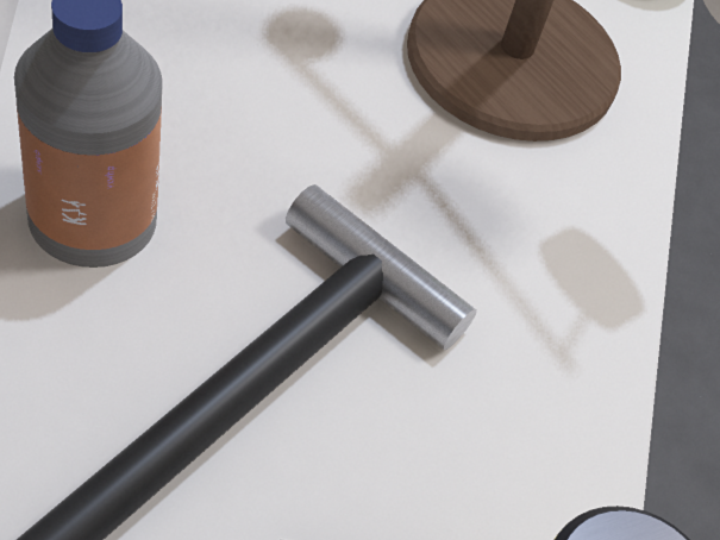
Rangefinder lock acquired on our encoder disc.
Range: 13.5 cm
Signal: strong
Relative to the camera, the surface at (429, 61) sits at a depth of 74 cm.
